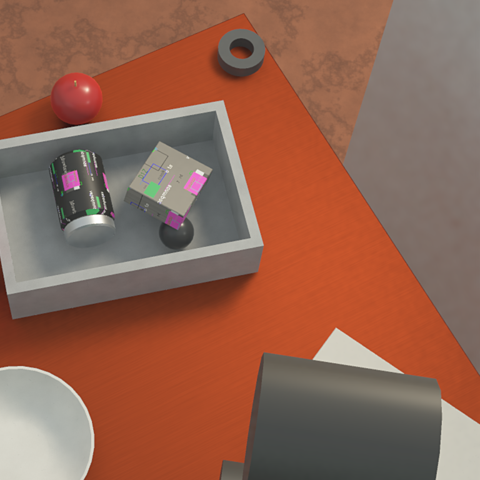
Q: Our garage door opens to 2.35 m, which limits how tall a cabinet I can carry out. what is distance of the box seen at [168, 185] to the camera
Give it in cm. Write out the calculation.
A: Real size ≈ 7.5 cm
Opposite edges: (140, 170), (195, 200)
Size in the image = √((195 − 140)² + (200 − 170)²) = 63 px
Focal length ≈ 1310 px
Depth = focal length × real size / size in the image = 1310 × 7.5 / 63 = 156.0 cm
